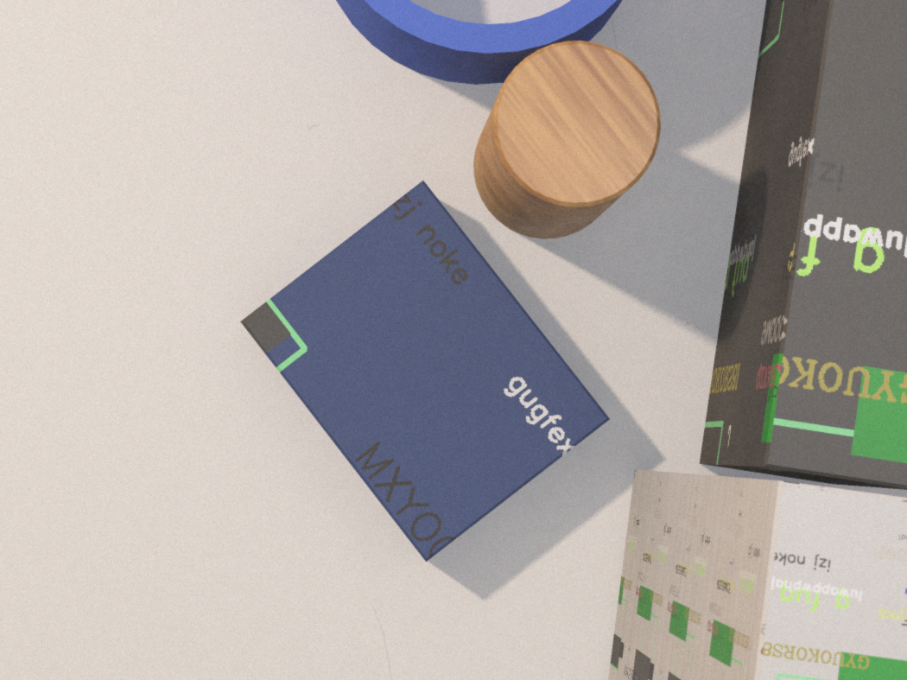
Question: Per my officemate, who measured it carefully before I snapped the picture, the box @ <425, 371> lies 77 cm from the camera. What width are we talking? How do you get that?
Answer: Distance from the camera = 77.0 cm (given)
Endpoints: (332, 251), (517, 490)
Apparent span = √((517 - 332)² + (490 - 251)²) = 302 px
Focal length ≈ 2160 px
True span = distance from the camera × apparent span / focal length = 77.0 × 302 / 2160 = 10.8 cm
